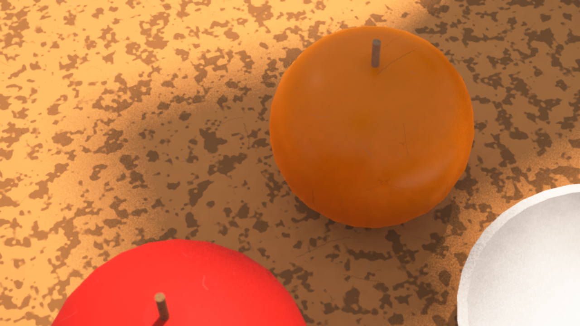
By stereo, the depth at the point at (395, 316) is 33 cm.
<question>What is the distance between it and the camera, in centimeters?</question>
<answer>33</answer>
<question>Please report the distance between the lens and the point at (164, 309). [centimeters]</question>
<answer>24.9</answer>
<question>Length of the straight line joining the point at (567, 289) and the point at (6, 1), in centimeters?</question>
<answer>25</answer>
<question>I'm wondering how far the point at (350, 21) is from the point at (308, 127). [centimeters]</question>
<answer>10.8</answer>
